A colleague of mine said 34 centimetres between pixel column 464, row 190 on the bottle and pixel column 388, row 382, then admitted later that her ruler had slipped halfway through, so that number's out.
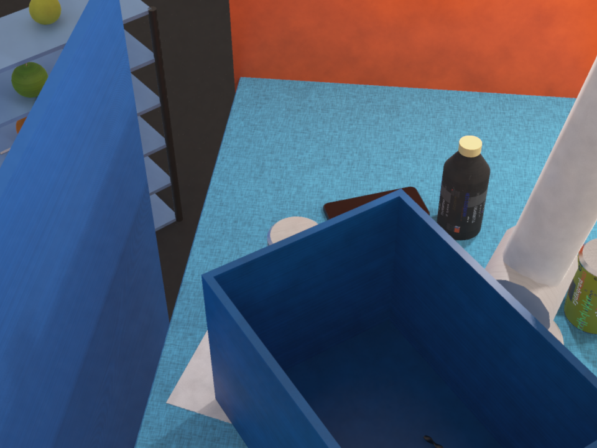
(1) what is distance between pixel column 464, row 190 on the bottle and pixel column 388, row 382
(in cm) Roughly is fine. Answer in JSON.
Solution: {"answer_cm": 29}
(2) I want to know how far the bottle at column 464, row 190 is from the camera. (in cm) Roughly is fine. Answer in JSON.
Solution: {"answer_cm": 131}
